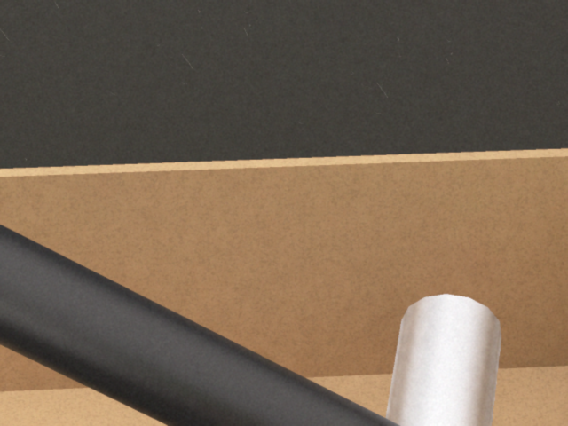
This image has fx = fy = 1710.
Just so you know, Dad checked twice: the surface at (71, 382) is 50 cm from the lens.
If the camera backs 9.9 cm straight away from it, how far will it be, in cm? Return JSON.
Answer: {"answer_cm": 59.9}
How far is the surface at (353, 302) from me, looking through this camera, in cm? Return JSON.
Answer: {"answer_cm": 49.4}
